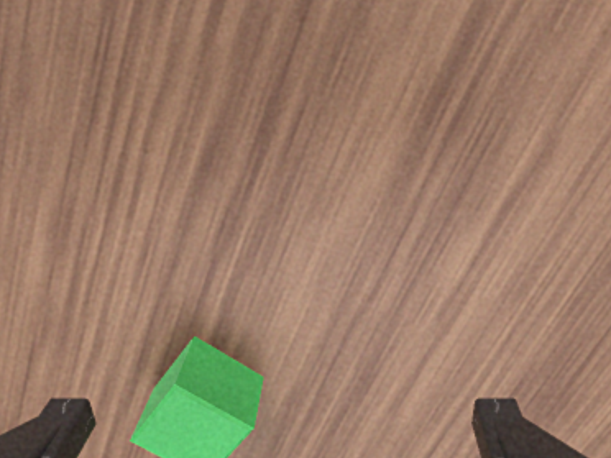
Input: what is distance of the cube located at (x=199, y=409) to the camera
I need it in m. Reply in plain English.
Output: Roughly 0.186 meters.
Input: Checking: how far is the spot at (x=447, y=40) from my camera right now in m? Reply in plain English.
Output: 0.168 meters from the camera.
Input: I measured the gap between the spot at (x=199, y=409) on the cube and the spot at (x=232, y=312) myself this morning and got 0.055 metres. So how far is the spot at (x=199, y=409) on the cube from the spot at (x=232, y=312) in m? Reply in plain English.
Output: 0.055 meters
